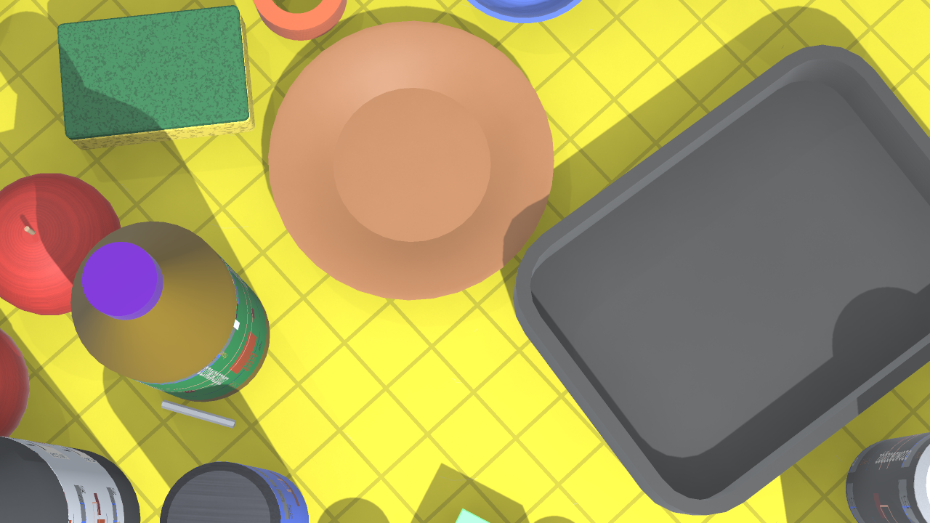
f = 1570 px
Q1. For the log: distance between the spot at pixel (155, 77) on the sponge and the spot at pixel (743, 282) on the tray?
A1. About 328mm apart.

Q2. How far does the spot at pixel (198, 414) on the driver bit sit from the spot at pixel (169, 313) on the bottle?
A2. roughly 175mm

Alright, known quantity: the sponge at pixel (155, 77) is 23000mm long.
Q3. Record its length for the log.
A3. I think there's been a mix-up: it looks like 98mm, not 23000mm.

